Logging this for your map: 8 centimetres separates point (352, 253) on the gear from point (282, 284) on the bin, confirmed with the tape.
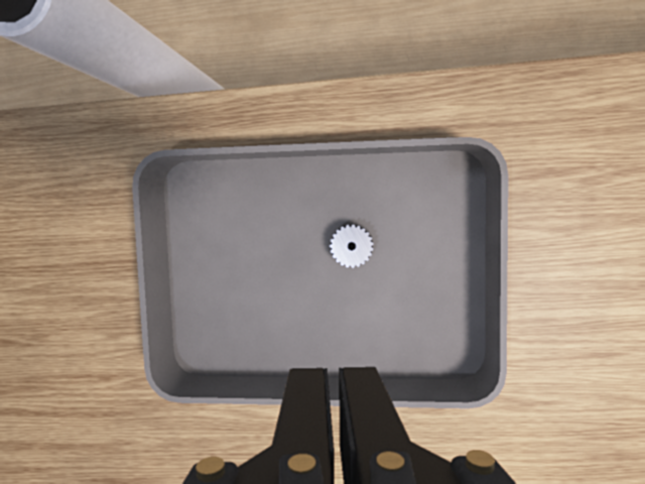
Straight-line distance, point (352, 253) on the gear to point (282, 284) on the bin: 8 centimetres.
